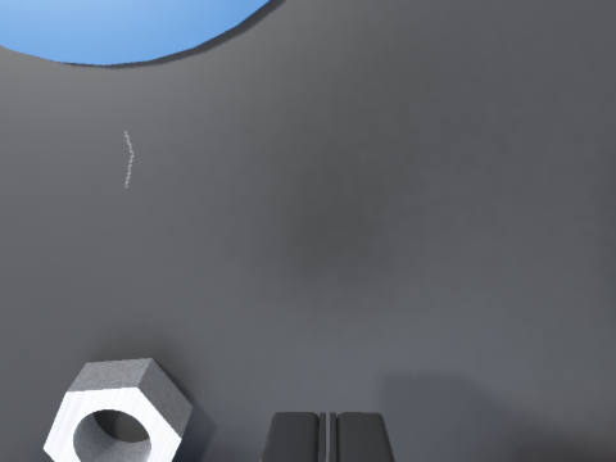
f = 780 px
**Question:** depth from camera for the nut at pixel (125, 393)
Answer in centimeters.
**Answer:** 16.1 centimeters

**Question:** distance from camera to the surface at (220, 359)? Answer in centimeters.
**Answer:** 17.3 centimeters

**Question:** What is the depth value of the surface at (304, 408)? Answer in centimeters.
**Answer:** 17.6 centimeters

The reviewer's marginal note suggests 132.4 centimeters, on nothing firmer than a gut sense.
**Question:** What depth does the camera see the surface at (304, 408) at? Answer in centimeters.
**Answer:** 17.6 centimeters

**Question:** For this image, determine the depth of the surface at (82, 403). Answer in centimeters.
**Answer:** 16.2 centimeters

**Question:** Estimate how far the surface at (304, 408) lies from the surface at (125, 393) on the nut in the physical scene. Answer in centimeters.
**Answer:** 4 centimeters

